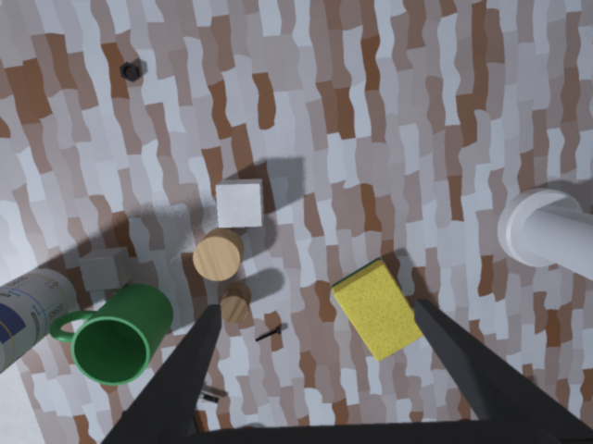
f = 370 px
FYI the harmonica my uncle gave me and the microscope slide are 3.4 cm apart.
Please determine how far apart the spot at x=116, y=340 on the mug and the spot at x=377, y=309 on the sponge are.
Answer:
Around 30.2 cm
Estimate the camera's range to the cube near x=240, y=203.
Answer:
Around 36.6 cm
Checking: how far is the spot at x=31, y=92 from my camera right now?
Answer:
Around 37.6 cm
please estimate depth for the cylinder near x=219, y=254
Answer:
Around 38.3 cm
